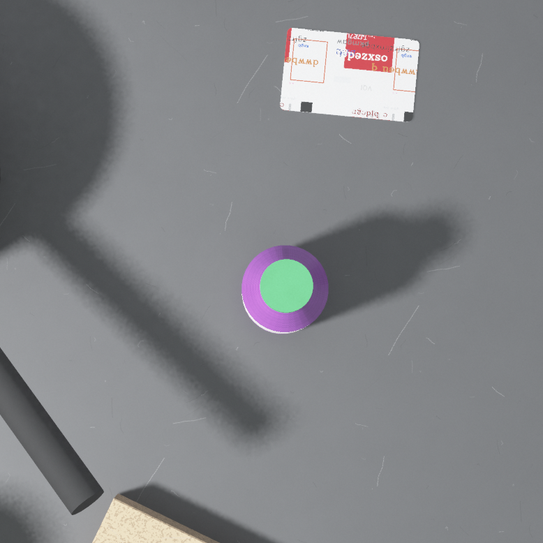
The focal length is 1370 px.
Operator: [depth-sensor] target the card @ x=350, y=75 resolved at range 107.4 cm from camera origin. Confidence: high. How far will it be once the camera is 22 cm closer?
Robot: 85.4 cm.
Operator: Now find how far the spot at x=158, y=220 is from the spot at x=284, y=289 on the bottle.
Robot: 16.8 cm.
